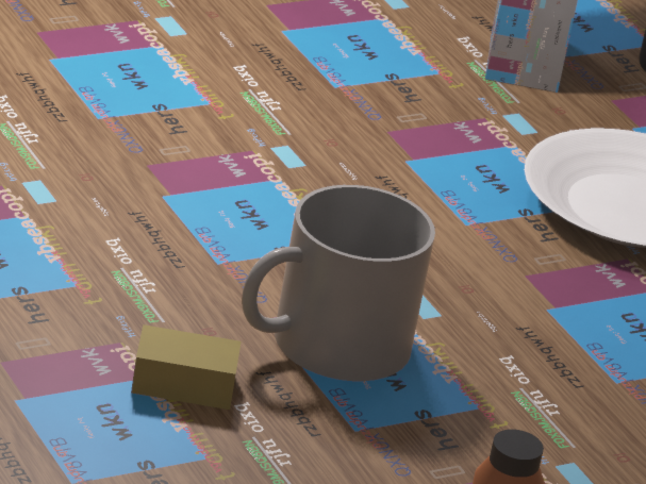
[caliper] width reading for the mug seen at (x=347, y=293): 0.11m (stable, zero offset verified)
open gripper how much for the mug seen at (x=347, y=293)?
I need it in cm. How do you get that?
True size = 11.0 cm, as given
No estimate is needed, so the answer is 11.0 cm.
